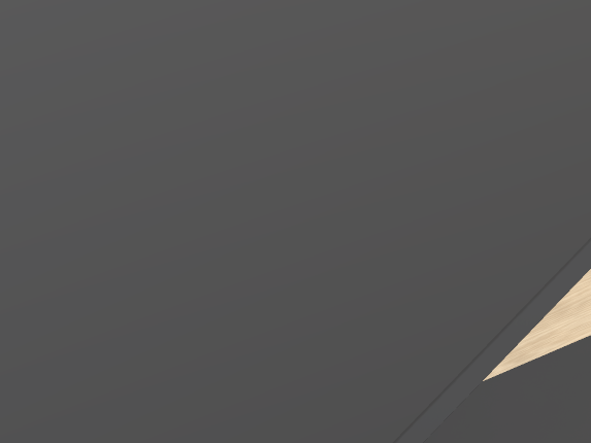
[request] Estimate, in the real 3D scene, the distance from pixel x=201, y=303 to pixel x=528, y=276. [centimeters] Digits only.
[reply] 14.4
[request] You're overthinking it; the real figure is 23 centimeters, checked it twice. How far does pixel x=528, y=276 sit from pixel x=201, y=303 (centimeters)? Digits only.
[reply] 23
